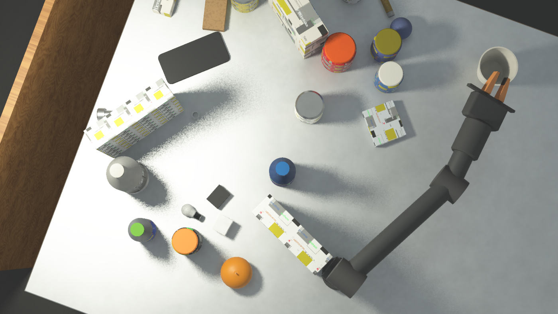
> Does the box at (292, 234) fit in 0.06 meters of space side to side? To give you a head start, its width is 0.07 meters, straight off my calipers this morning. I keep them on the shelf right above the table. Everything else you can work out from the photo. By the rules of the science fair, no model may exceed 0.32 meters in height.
no
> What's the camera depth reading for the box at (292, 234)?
The depth is 3.54 meters.
